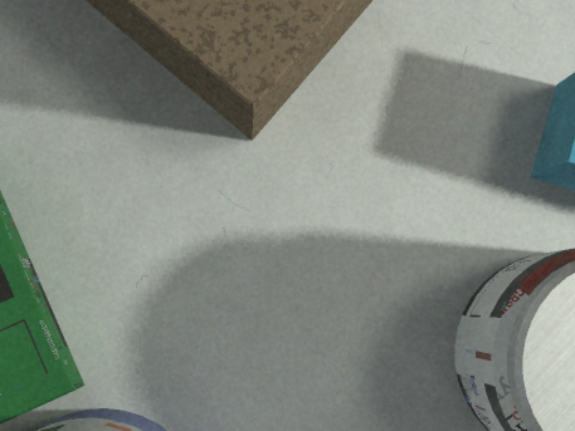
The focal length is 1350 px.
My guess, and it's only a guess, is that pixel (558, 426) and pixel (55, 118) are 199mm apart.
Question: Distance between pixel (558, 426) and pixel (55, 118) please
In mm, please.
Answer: approximately 210mm

